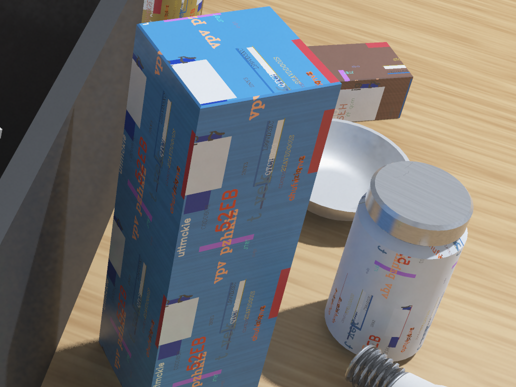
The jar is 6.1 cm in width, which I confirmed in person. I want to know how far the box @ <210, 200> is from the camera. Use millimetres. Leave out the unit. 472
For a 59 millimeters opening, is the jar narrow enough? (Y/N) N
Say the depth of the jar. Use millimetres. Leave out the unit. 572
